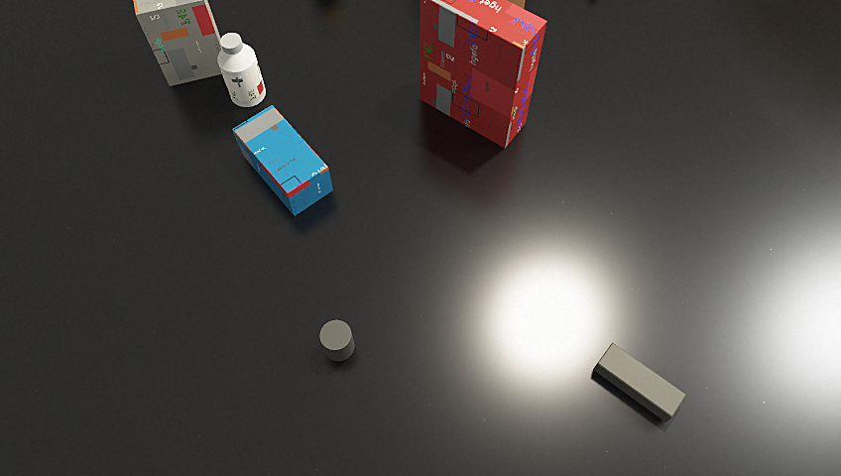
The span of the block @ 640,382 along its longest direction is 10.7 centimetres.
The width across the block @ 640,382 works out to 4.1 centimetres.
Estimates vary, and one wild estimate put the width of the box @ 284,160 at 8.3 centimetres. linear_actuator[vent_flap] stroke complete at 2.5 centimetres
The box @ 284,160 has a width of 7.9 centimetres.
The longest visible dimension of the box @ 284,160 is 15.2 centimetres.
